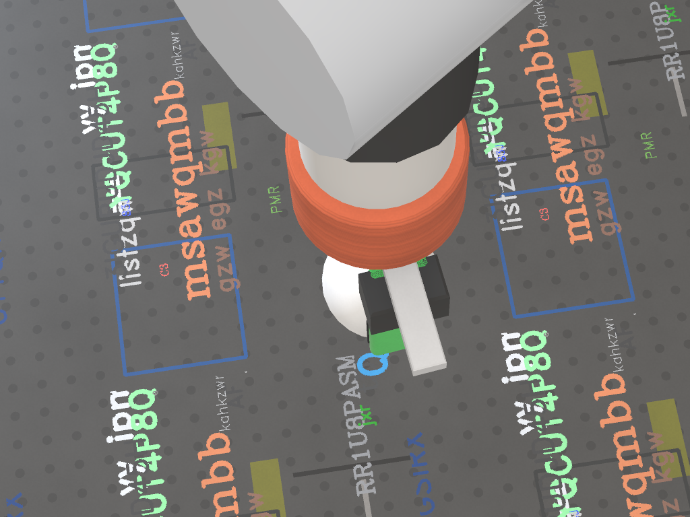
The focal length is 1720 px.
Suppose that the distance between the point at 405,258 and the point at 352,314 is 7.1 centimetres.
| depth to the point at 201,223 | 69 centimetres |
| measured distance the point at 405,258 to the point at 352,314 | 7.1 centimetres |
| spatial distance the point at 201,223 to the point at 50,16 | 11.7 centimetres |
